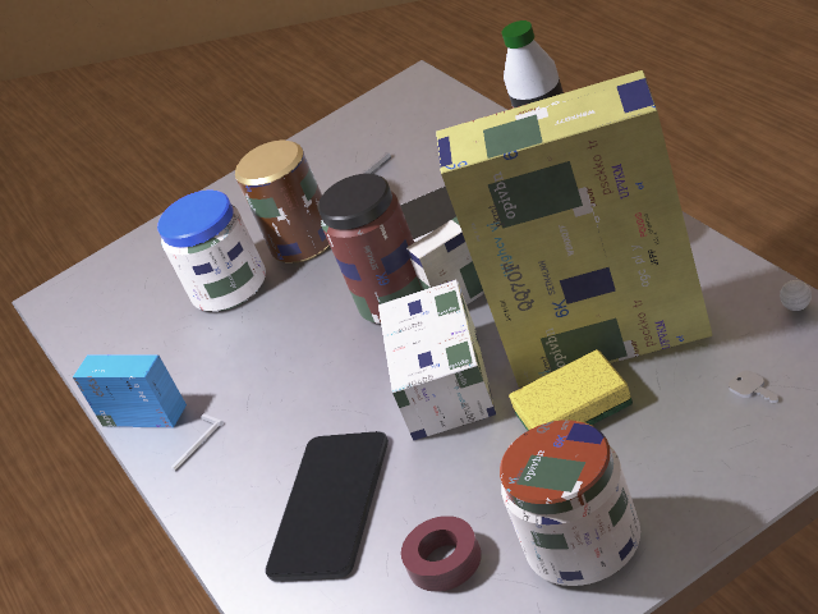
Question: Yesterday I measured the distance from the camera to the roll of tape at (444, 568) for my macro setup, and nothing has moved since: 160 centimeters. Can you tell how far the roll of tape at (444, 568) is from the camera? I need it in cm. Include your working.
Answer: Depth = 160.0 cm (from the question)
So the depth is 160.0 cm.
